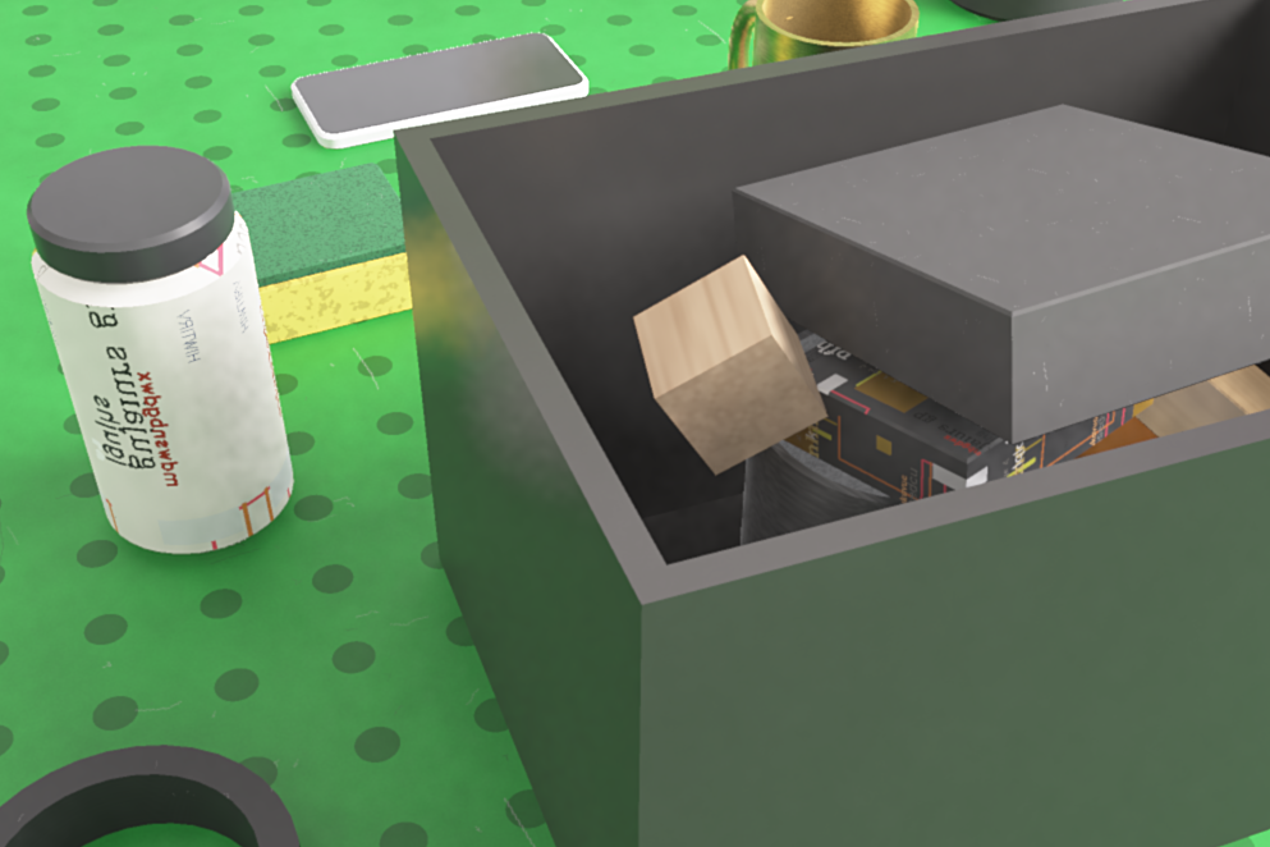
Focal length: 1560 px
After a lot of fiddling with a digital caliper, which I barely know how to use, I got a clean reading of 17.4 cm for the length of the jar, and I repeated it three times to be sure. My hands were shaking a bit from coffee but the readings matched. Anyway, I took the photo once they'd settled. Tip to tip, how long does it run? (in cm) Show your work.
Actual size ~ 17.4 cm (from the question)
Answer: 17.4 cm
